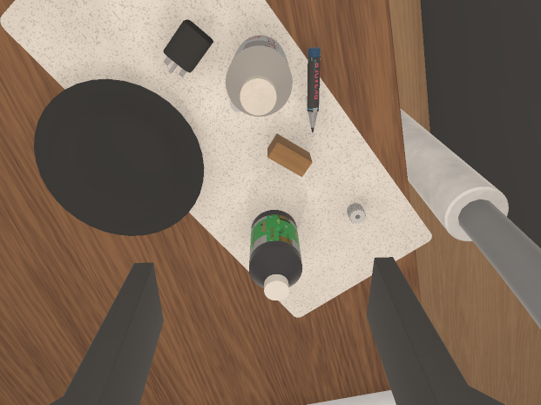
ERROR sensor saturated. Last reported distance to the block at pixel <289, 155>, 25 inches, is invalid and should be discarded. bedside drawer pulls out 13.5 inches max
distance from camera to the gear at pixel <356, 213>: 22.6 inches
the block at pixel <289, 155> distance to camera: 20.4 inches
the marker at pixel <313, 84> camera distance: 19.6 inches
